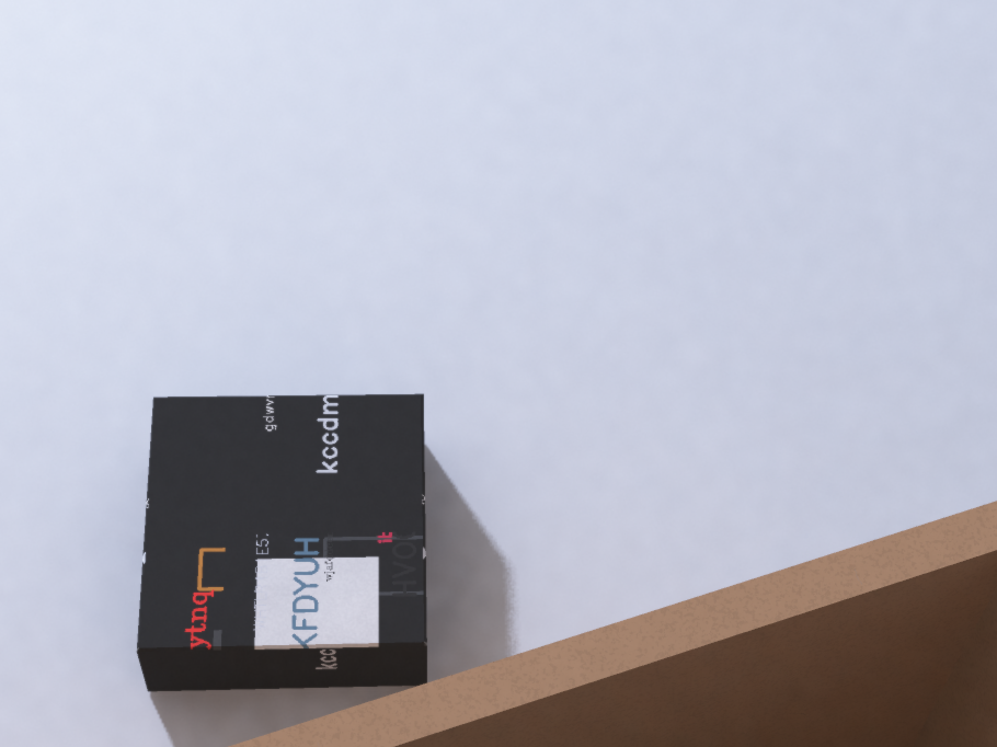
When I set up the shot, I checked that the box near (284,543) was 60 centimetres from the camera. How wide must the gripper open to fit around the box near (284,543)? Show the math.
Depth: about 60.0 cm (your figure)
Opposite edges: (143, 544), (425, 540)
Span in pixels = sqrt((425 - 143)^2 + (544 - 540)^2) = 282 px
Focal length: about 2110 px
Physical span = depth * span in pixels / focal length = 60.0 * 282 / 2110 = 8.0 cm
